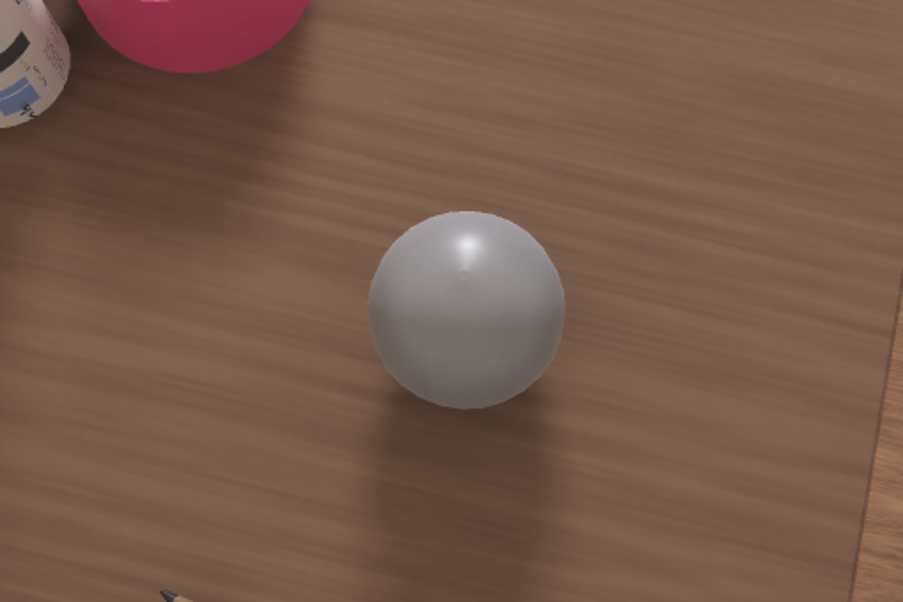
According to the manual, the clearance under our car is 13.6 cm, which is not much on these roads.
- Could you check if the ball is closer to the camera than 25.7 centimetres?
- No.
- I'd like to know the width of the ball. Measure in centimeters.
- 6.4 centimetres.
